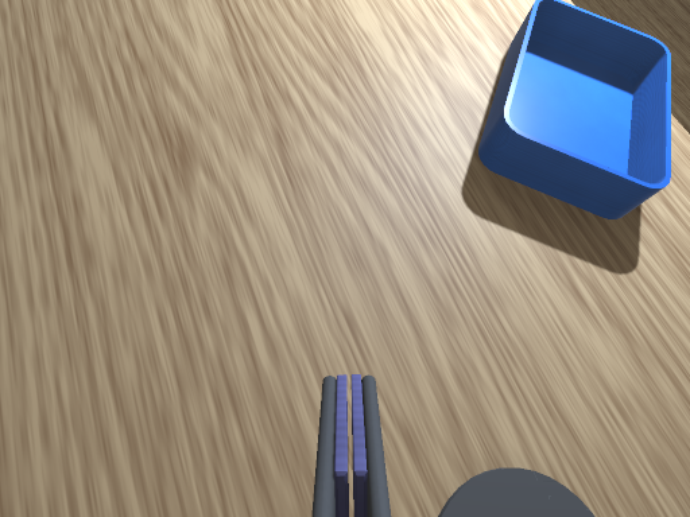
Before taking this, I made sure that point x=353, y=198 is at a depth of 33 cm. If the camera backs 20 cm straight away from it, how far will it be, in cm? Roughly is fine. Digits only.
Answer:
53
